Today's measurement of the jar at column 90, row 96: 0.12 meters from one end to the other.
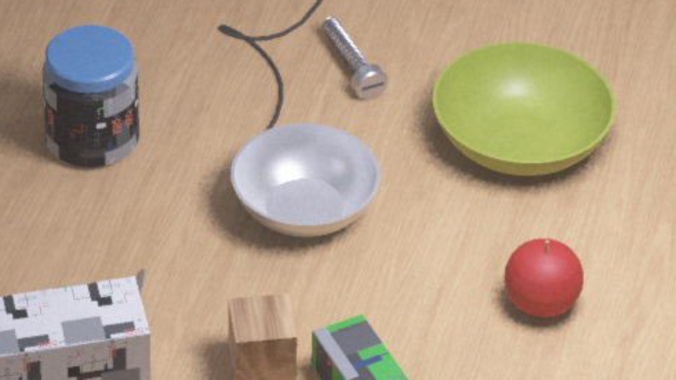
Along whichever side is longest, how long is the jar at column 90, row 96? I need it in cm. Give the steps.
Physical size = 12.0 cm, as given
Answer: 12.0 cm
